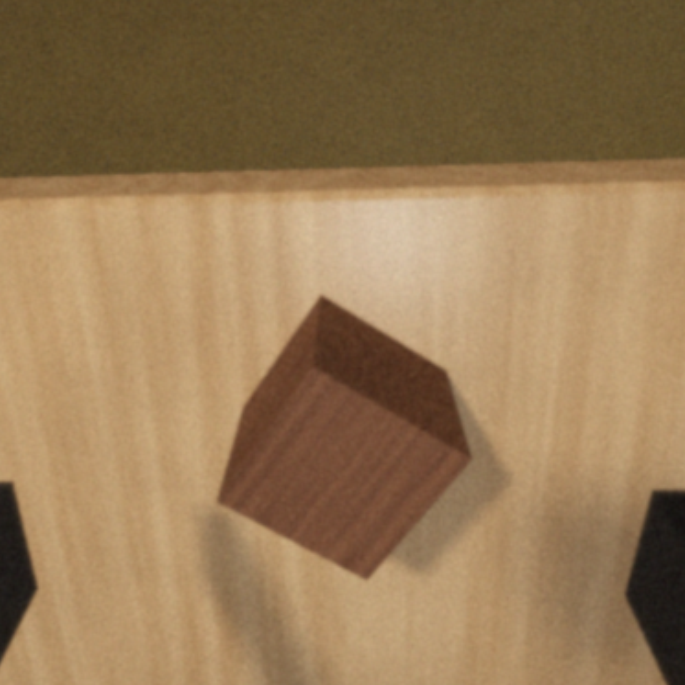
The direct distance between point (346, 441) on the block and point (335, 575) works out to 0.08 metres.
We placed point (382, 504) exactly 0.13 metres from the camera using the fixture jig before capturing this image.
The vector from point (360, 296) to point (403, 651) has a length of 0.11 metres.
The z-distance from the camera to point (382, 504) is 0.13 metres.
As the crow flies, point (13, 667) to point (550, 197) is 0.19 metres.
